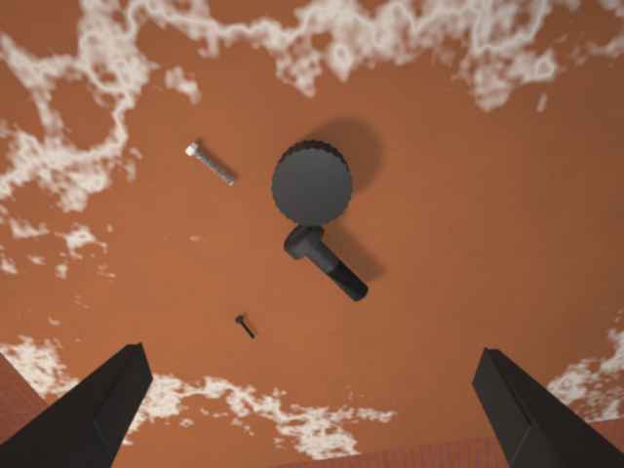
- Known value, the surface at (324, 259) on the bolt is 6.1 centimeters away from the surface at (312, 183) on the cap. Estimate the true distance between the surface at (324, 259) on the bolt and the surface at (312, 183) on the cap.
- Using the given value, 6.1 centimeters.
